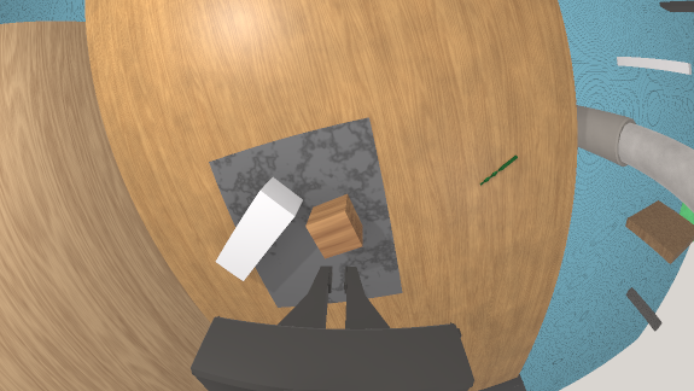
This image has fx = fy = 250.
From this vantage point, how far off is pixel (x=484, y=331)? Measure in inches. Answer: 17.2
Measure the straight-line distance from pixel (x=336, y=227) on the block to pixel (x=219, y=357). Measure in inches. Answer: 8.4
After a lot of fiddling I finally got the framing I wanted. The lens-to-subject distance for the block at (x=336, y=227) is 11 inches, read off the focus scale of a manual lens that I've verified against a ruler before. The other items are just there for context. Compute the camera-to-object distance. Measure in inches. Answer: 11
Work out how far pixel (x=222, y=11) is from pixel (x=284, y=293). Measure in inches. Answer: 16.7
